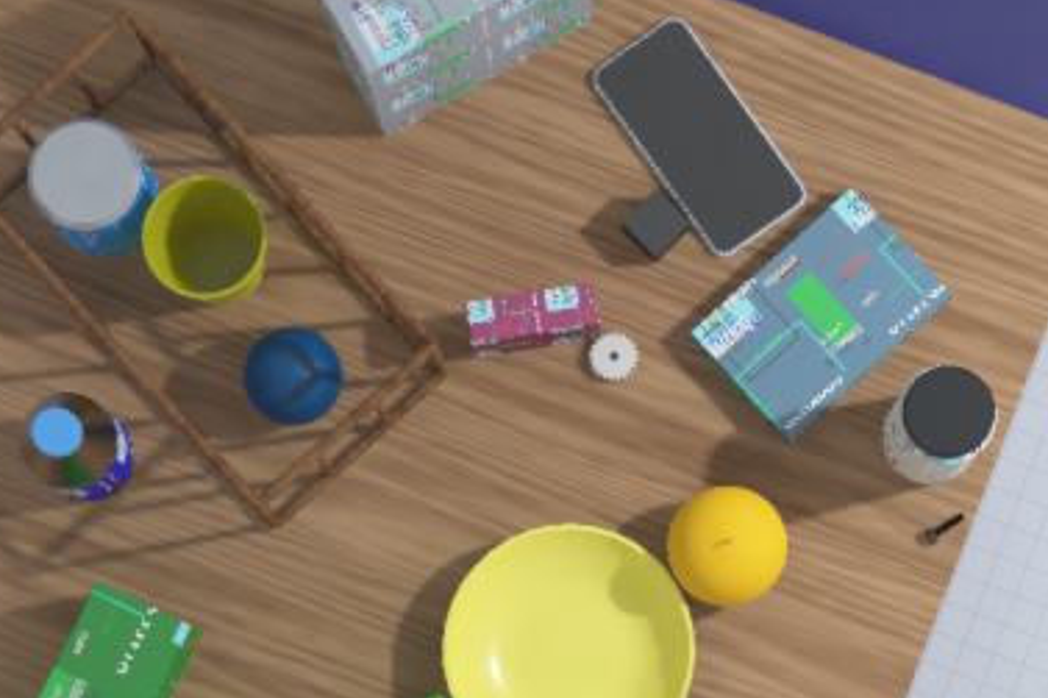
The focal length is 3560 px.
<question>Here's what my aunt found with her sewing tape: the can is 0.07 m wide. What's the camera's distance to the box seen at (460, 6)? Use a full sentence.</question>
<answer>The range from the camera to the box seen at (460, 6) is 2.22 m.</answer>
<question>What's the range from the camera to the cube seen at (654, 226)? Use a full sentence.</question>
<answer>The range from the camera to the cube seen at (654, 226) is 2.37 m.</answer>
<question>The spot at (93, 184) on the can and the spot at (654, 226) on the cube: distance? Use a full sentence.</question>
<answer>The direct distance between the spot at (93, 184) on the can and the spot at (654, 226) on the cube works out to 0.37 m.</answer>
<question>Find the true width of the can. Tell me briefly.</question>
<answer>Width-wise, the can comes in at 0.07 m.</answer>
